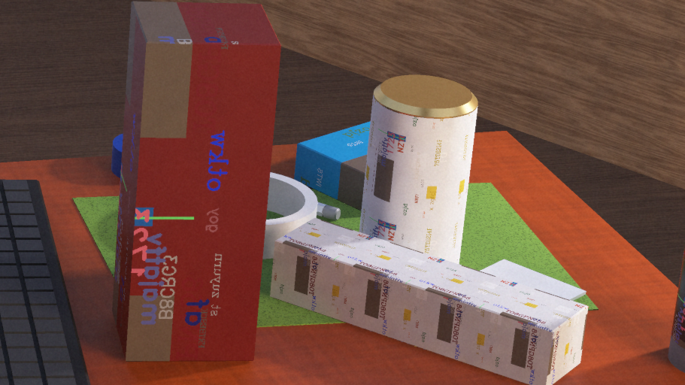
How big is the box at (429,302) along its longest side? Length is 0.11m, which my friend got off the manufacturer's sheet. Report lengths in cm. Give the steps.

Actual size = 11.0 cm (given)
So the length is 11.0 cm.
